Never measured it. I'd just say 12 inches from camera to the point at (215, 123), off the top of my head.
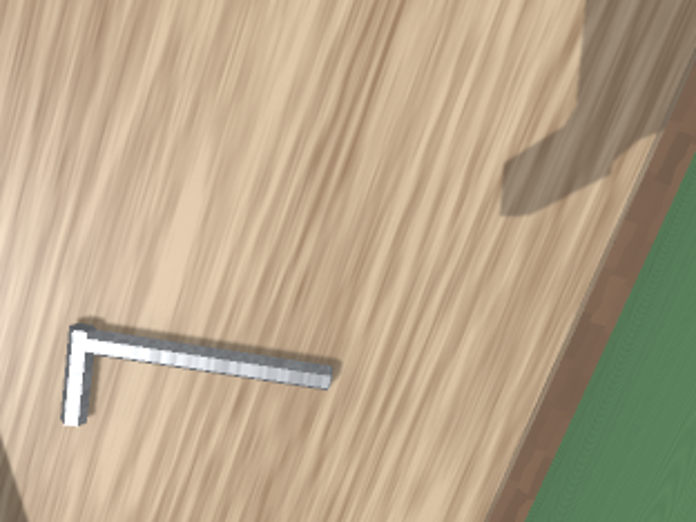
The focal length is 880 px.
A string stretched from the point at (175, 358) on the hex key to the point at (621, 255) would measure 30.9 inches.
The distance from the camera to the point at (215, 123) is 6.4 inches.
